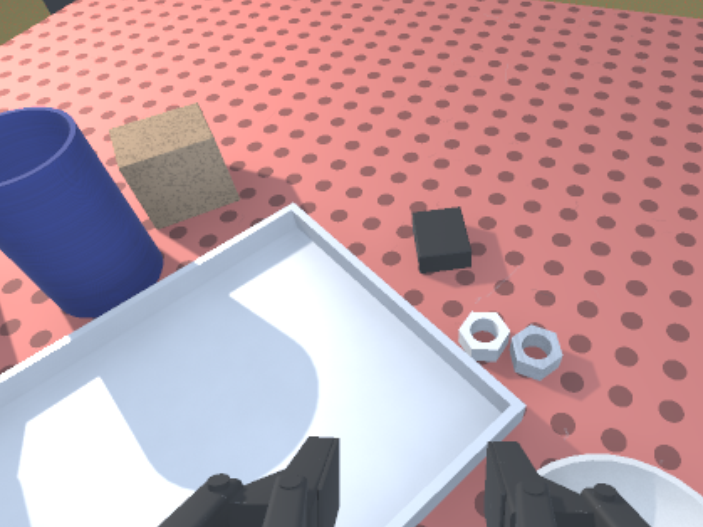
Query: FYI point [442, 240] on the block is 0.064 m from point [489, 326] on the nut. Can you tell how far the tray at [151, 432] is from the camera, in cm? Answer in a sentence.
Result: That's 28.1 cm.
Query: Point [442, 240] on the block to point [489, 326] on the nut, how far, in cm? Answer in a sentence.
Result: I get 6.4 cm.
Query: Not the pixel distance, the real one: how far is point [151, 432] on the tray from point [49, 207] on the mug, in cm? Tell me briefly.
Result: Straight line: 12.5 cm.
